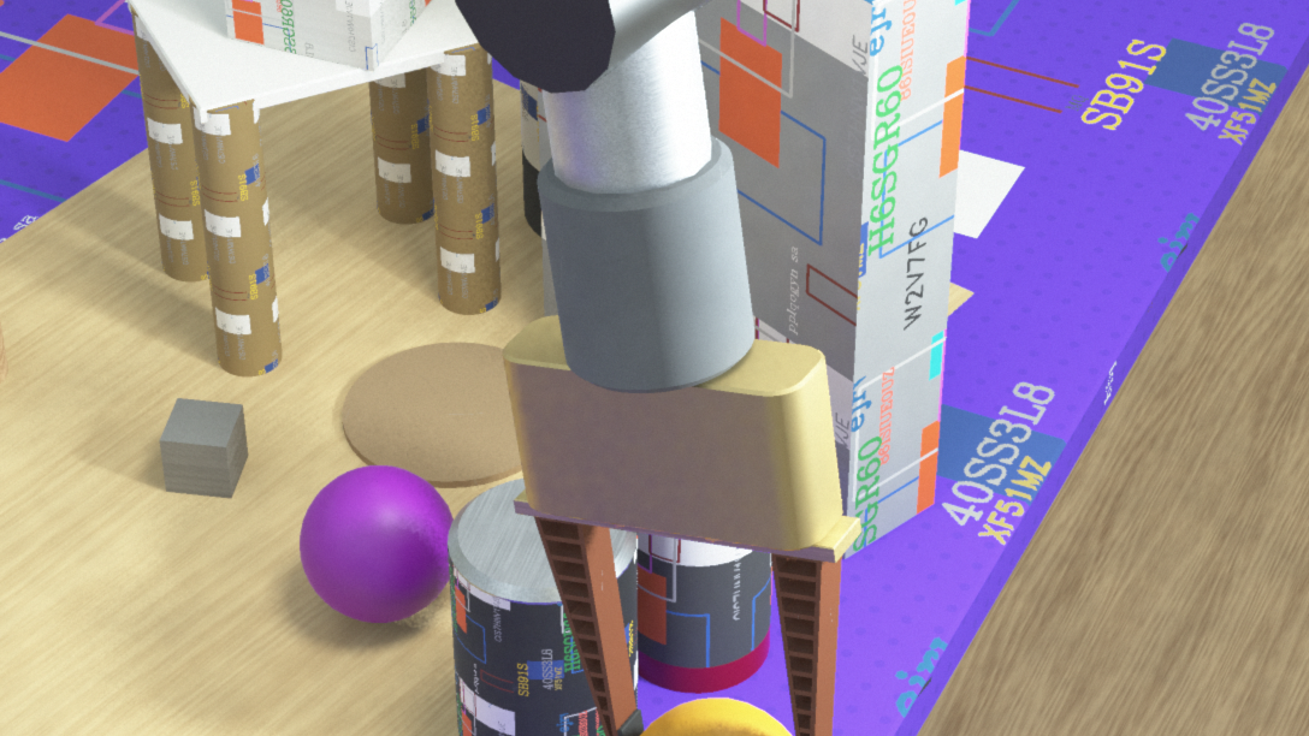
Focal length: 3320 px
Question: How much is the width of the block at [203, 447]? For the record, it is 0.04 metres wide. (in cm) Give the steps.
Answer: Actual size: about 4.0 cm (from the question)
So the width is 4.0 cm.
